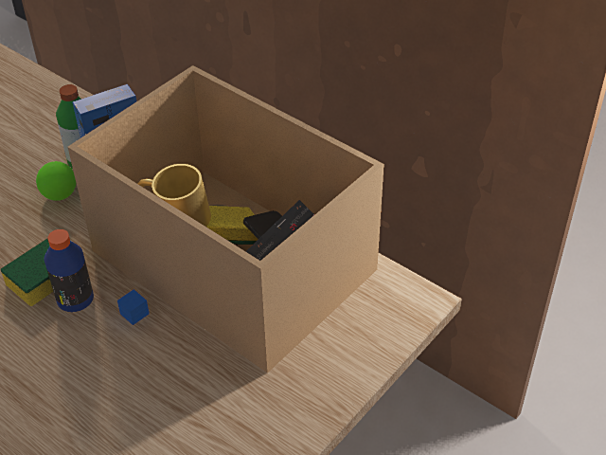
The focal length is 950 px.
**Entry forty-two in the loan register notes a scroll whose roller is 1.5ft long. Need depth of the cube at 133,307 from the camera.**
Roughly 4.6ft from the viewpoint.

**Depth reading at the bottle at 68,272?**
4.5ft from the camera.

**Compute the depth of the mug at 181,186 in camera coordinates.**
The mug at 181,186 sits about 4.7ft away.

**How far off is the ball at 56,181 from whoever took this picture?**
Roughly 5.2ft from the viewpoint.

